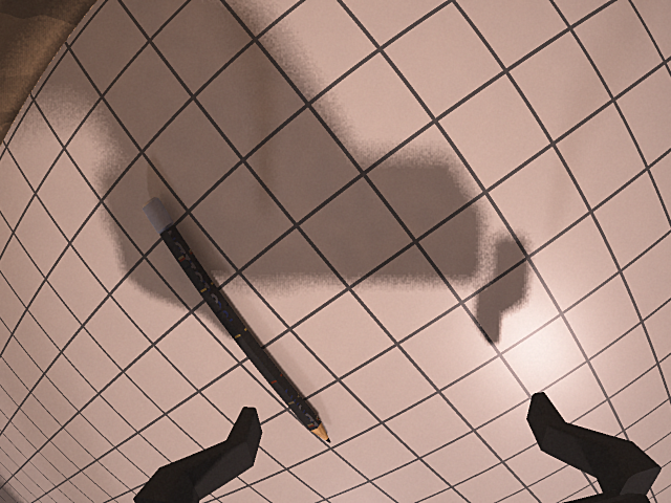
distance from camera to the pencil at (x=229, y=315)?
The distance between the lens and the pencil at (x=229, y=315) is 15.5 centimetres.
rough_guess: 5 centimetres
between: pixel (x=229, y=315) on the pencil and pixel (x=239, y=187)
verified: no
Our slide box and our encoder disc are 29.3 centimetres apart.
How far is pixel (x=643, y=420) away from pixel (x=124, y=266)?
Going straight from pixel (x=643, y=420) to pixel (x=124, y=266) covers 25.9 centimetres.
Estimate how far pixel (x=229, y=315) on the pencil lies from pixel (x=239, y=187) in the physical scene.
The distance from pixel (x=229, y=315) on the pencil to pixel (x=239, y=187) is 4.9 centimetres.
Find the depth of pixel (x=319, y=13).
The camera sees pixel (x=319, y=13) at a depth of 12.2 centimetres.
